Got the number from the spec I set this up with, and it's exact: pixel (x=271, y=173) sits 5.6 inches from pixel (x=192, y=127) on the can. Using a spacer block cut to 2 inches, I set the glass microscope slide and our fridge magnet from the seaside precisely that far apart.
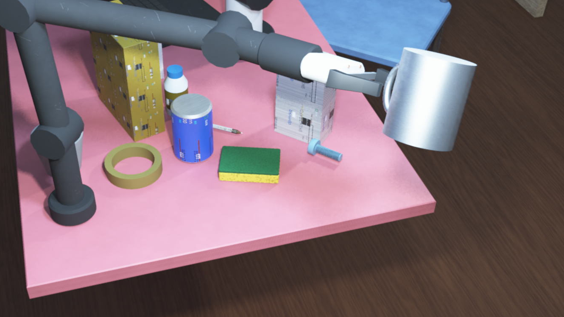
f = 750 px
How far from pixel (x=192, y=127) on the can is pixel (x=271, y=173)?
5.6 inches.
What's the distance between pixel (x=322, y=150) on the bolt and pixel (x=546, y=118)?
Approximately 54.1 inches.
